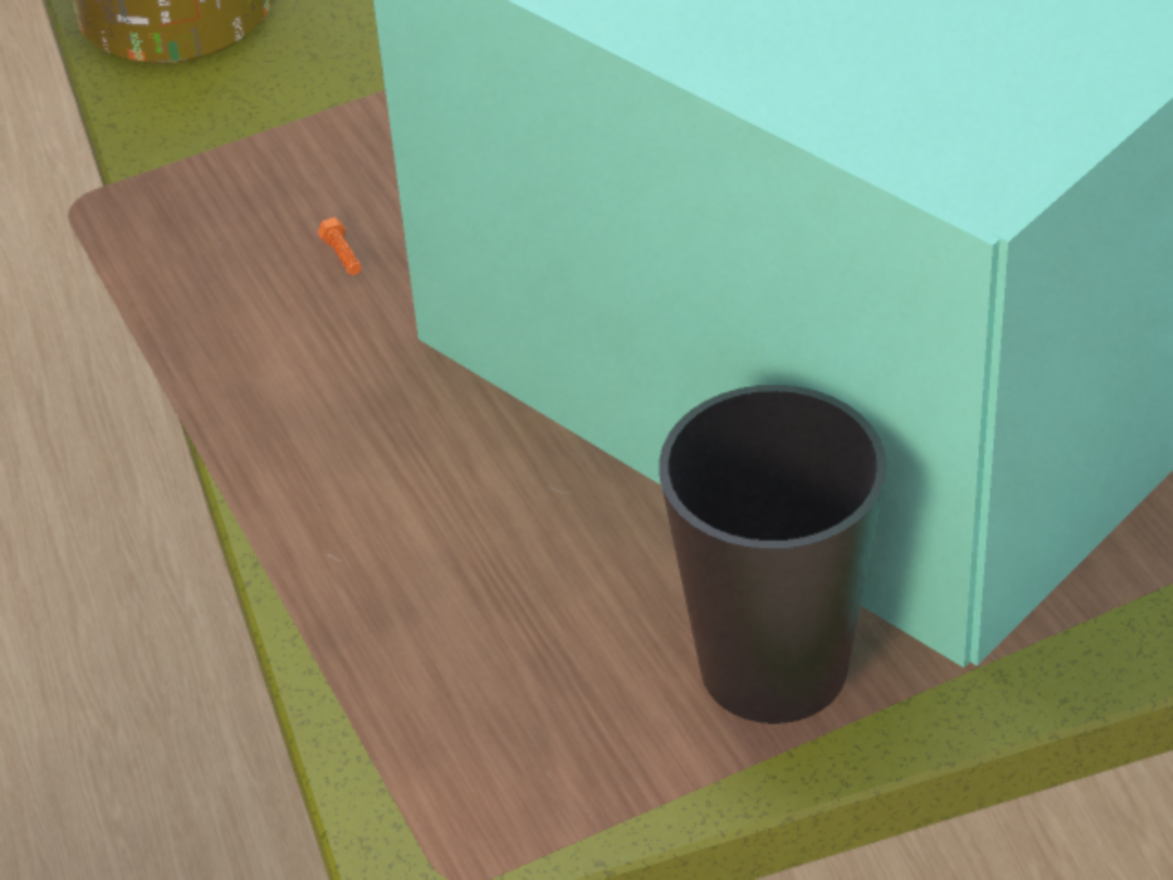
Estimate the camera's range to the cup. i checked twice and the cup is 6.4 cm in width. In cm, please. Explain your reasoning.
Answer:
Physical size = 6.4 cm (as stated)
Edge pixels: (670, 533), (865, 571)
Size in pixels = sqrt((865 - 670)^2 + (571 - 533)^2) = 199 px
Focal length: about 2770 px
Distance from the camera = focal length * physical size / size in pixels = 2770 * 6.4 / 199 = 89.1 cm
